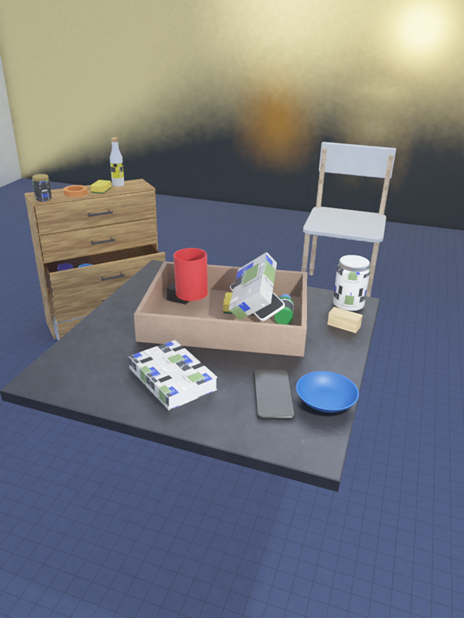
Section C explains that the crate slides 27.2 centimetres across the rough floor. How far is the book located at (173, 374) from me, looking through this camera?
112.4 centimetres.
